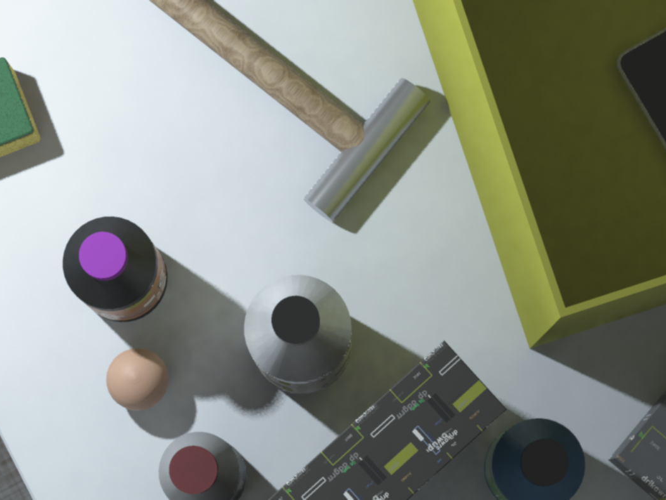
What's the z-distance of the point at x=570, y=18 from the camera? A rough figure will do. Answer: Around 1.5 m.
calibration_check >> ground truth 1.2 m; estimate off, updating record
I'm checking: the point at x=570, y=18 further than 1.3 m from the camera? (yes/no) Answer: No.
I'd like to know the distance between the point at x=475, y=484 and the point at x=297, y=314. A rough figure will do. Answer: Around 0.2 m.
